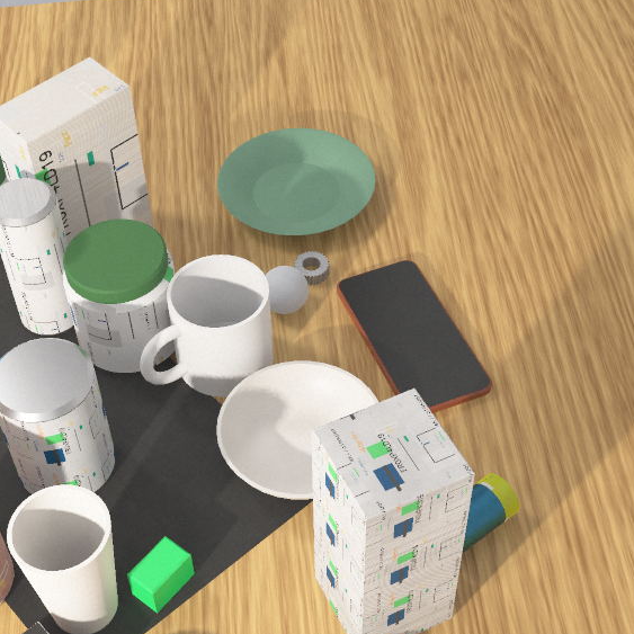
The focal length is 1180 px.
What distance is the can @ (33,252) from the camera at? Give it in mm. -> Estimated at 895 mm.
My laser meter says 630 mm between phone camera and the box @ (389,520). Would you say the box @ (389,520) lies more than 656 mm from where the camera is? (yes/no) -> no
